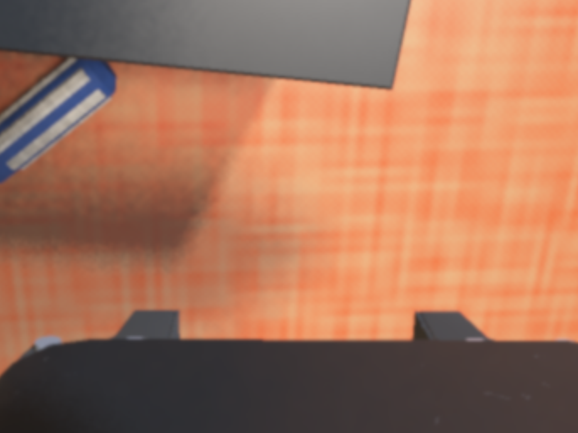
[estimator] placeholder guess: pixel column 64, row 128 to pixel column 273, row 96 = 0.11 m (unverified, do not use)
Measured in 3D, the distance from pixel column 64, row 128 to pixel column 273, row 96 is 0.06 m.
